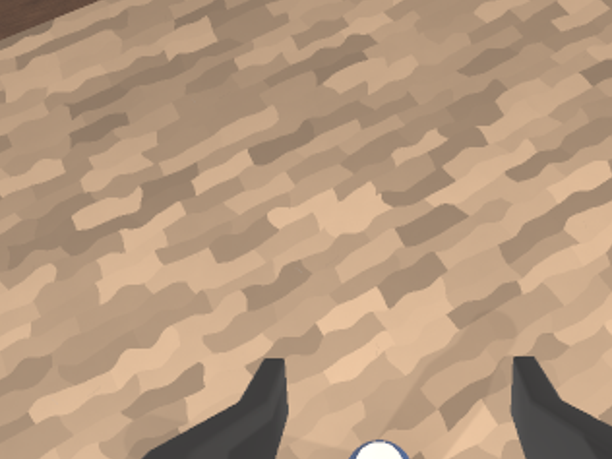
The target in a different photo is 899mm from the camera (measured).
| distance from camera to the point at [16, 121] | 704mm |
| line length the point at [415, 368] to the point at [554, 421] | 396mm |
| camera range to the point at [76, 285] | 602mm |
